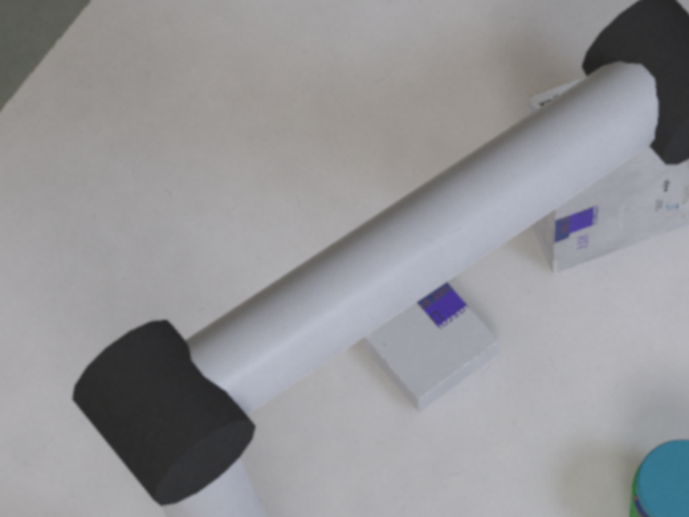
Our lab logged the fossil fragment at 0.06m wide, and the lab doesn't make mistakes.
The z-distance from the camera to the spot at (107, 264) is 3.39m.
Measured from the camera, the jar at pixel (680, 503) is 3.19m away.
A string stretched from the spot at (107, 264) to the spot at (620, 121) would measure 0.73m.
